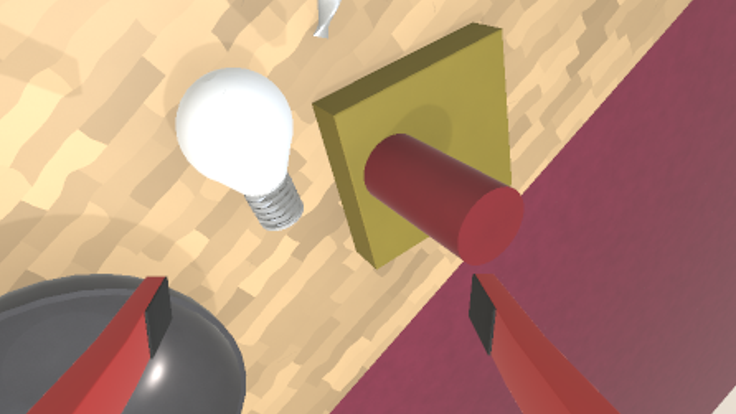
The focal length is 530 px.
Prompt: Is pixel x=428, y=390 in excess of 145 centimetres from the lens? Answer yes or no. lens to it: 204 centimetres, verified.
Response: Yes.

